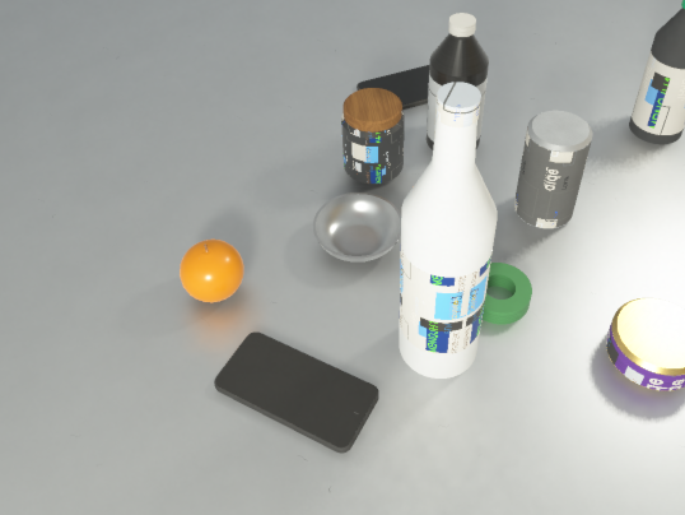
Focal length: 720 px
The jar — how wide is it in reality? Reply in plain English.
Around 6.9 centimeters across.
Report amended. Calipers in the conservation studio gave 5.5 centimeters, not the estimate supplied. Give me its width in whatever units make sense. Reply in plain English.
5.5 centimeters wide.
